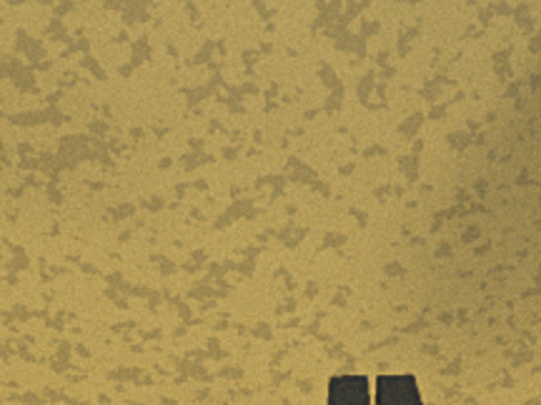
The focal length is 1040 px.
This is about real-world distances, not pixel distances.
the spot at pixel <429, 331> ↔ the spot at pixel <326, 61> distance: 0.056 m
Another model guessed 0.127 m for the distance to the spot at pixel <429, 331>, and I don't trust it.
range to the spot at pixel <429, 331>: 0.184 m
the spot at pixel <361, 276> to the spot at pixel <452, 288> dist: 0.016 m
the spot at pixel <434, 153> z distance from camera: 0.164 m
